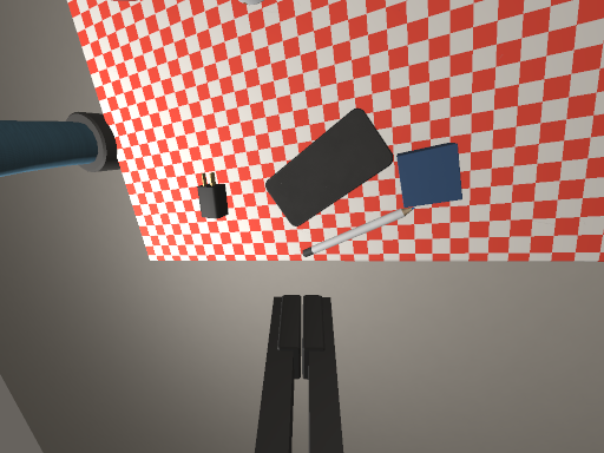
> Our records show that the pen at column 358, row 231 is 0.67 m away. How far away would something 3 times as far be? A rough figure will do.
2.01 m
